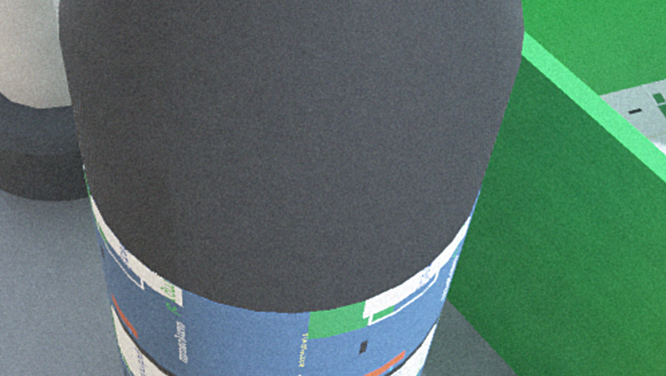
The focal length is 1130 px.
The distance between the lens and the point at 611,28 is 434 millimeters.
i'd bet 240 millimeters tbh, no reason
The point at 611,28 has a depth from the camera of 434 millimeters.
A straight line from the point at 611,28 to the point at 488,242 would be 144 millimeters long.
